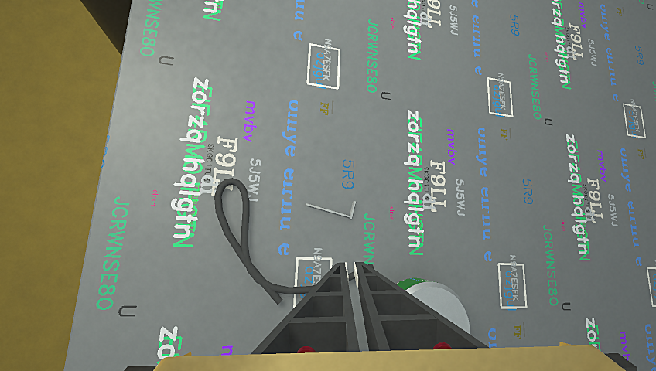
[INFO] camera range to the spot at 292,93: 12.3 in
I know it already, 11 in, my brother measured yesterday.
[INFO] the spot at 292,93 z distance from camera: 11 in
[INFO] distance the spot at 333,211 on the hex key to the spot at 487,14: 12.1 in
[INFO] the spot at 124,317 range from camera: 8.6 in
